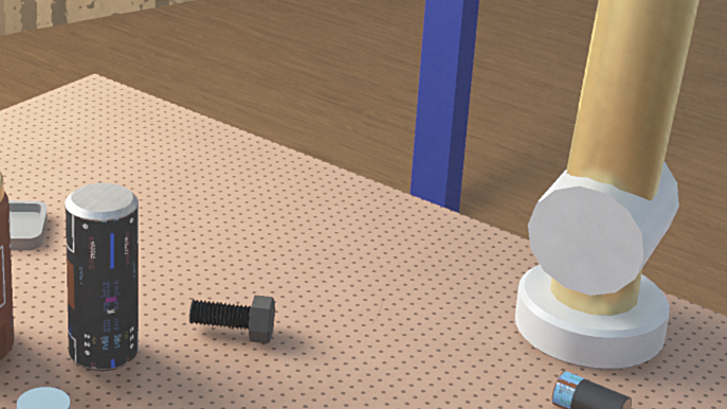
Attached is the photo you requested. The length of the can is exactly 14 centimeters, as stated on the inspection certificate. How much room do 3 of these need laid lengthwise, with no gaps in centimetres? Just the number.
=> 42
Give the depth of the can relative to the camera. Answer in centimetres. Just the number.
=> 105.4
